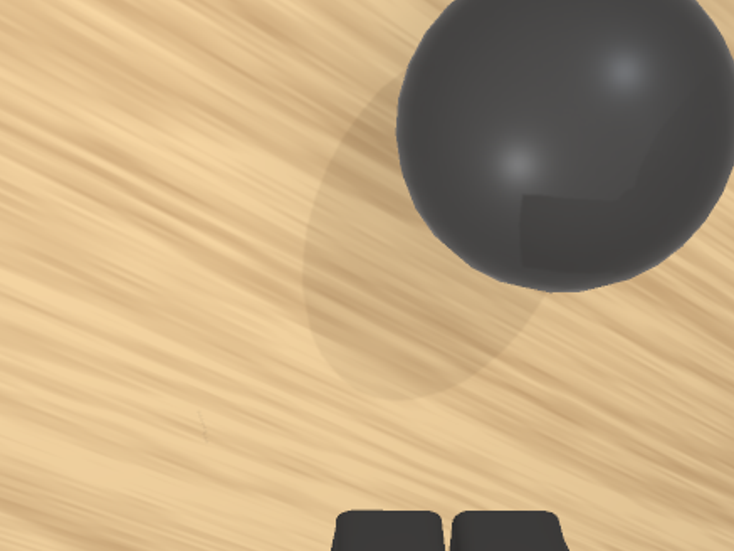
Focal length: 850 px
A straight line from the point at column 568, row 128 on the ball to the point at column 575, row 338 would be 0.09 m long.
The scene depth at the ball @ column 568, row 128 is 0.12 m.
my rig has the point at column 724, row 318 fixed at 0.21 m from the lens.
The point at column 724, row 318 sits 0.21 m from the camera.
